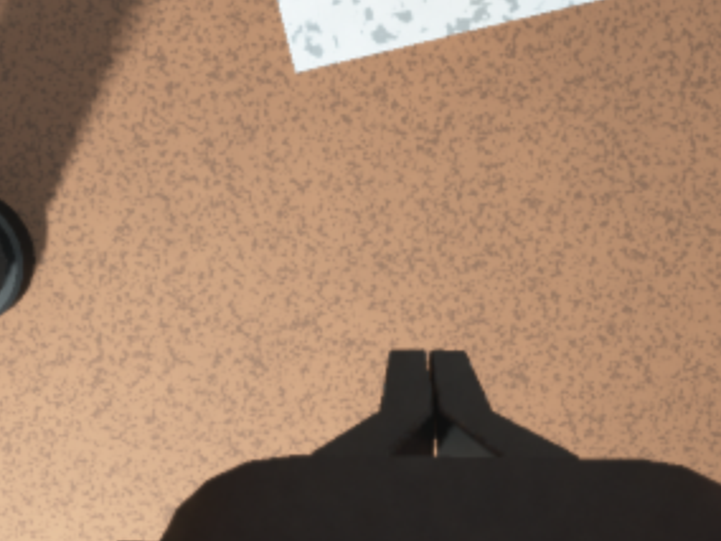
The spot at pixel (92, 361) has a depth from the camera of 547 mm.
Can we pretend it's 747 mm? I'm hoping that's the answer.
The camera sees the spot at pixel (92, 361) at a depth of 547 mm.
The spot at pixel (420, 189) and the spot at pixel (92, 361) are 247 mm apart.
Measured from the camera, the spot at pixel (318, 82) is 494 mm away.
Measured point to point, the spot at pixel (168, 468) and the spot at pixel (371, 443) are 470 mm apart.
